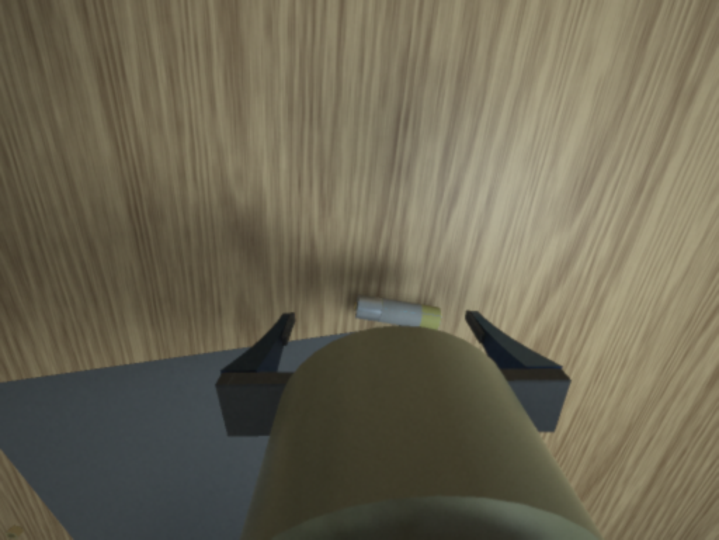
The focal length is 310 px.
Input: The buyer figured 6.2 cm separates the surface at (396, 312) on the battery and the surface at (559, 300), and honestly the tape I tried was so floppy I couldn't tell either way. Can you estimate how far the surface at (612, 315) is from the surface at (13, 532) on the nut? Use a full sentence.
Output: Going straight from the surface at (13, 532) on the nut to the surface at (612, 315) covers 49.9 cm.
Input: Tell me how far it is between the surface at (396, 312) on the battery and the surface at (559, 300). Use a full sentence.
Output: A string stretched from the surface at (396, 312) on the battery to the surface at (559, 300) would measure 10.5 cm.
